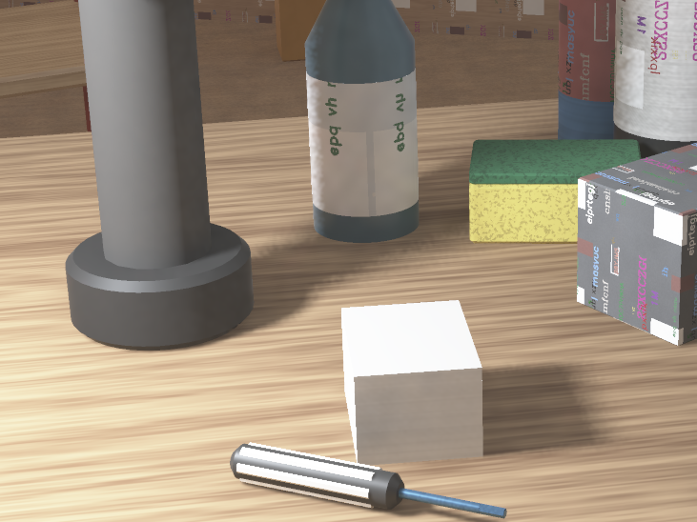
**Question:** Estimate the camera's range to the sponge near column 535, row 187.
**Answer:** around 890 mm

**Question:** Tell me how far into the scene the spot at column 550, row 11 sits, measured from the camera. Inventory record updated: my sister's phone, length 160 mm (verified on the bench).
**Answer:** around 4233 mm

